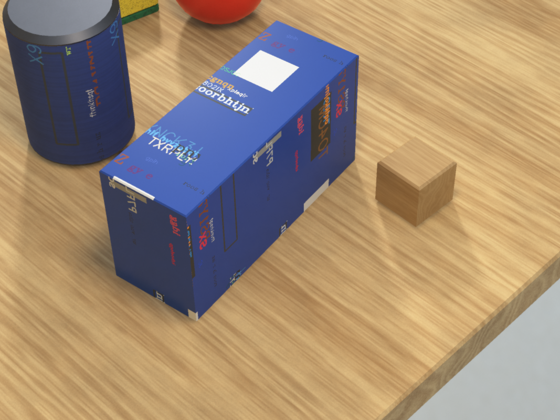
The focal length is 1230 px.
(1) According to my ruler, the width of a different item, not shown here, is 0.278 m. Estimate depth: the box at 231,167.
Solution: 0.701 m.
